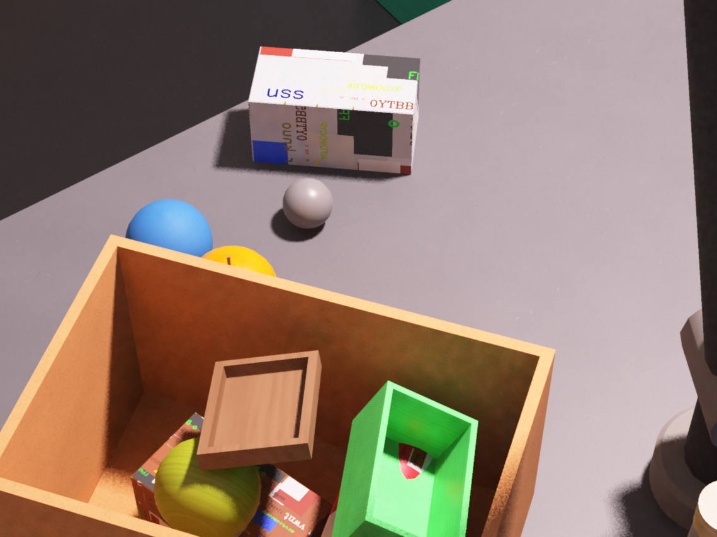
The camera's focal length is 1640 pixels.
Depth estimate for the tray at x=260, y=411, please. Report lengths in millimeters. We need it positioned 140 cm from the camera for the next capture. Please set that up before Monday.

1027

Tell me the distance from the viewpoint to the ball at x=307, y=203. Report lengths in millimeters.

1274

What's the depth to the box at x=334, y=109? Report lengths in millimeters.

1291

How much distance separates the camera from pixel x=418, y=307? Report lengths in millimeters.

1253

